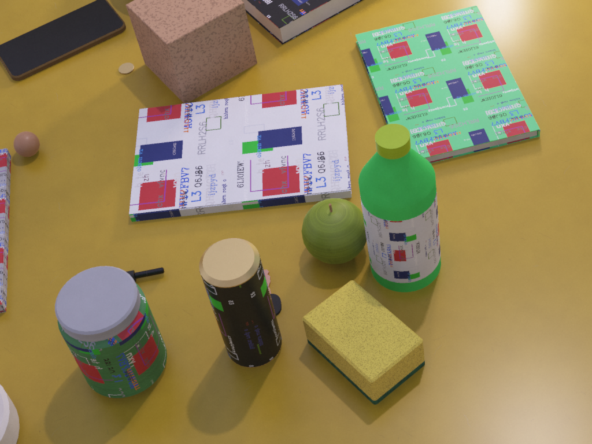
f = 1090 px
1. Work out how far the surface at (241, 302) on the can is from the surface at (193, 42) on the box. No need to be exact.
About 39 cm.
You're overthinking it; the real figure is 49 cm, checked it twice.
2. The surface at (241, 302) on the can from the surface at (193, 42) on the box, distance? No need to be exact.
49 cm.
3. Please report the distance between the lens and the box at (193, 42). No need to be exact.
About 151 cm.
